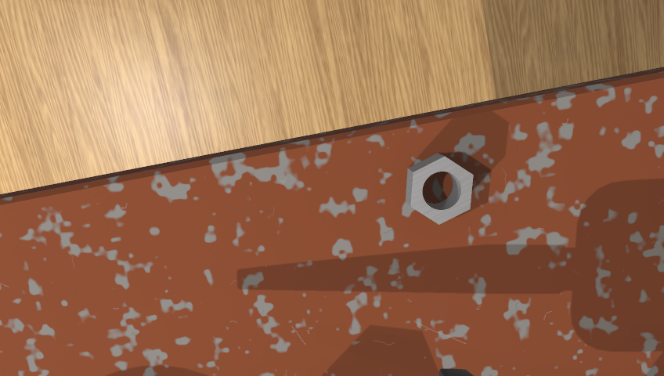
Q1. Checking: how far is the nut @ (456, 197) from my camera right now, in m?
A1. 0.16

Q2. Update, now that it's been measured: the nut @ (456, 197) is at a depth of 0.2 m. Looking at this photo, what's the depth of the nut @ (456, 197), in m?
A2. 0.2

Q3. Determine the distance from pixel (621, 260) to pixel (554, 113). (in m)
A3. 0.07

